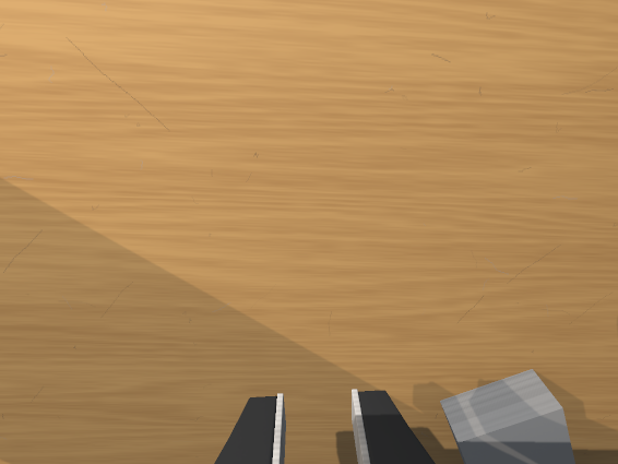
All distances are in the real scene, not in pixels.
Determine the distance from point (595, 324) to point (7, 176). 0.197 m
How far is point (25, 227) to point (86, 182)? 0.025 m
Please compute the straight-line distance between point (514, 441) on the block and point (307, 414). 0.074 m
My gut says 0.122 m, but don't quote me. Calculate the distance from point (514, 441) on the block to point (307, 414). 0.074 m
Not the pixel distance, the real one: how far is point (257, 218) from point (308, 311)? 0.037 m
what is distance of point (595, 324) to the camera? 0.148 m
